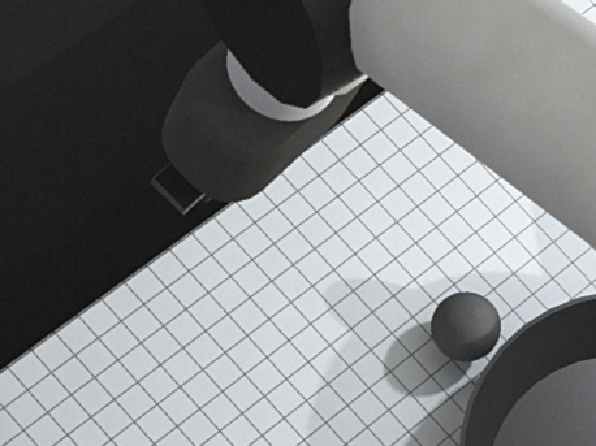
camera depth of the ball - 1.53 metres
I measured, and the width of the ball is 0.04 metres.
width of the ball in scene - 0.04 metres
